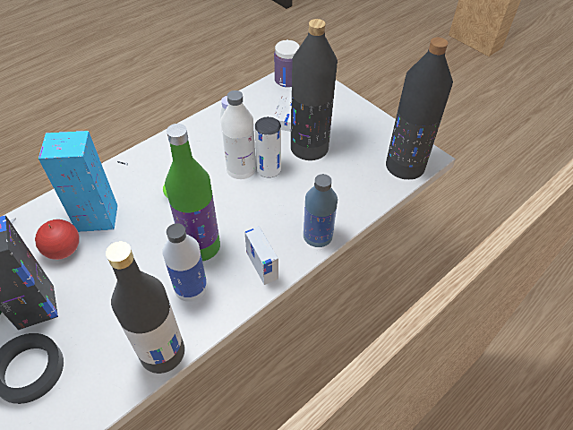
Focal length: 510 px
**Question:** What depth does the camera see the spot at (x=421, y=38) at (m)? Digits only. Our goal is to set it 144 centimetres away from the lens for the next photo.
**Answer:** 2.544

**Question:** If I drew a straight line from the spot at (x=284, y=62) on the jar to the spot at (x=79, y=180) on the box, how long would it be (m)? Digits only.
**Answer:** 0.586

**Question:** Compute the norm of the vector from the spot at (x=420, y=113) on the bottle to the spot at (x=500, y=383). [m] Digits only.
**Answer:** 0.913

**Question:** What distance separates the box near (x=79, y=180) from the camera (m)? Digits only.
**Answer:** 0.909

